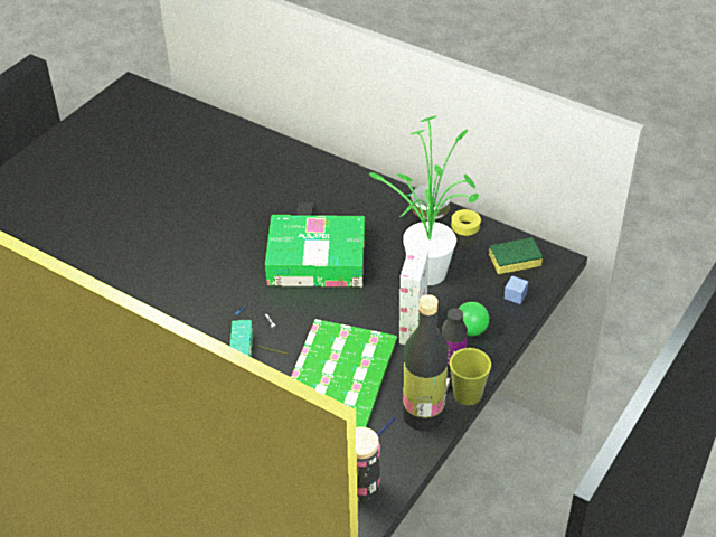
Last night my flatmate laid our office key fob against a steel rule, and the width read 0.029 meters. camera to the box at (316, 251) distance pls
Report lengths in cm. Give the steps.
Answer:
Physical span ≈ 19.4 cm
Edges: (267, 251), (363, 251)
Apparent span = 363 - 267 = 96 px
Focal length ≈ 1160 px
Distance = focal length × physical span / apparent span = 1160 × 19.4 / 96 = 234.4 cm
